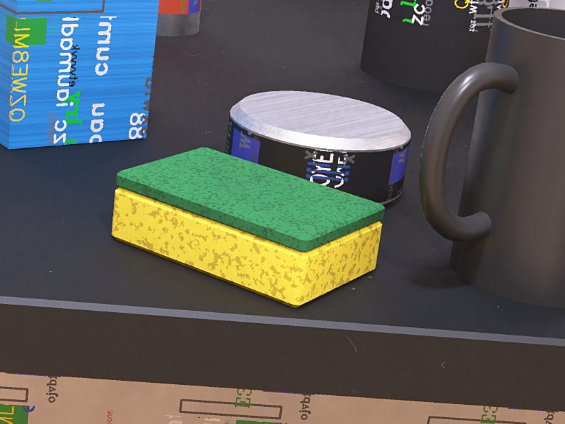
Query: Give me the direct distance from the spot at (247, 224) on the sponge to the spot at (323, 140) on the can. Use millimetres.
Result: 103 mm
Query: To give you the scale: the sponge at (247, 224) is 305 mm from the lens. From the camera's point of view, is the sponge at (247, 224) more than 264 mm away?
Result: yes
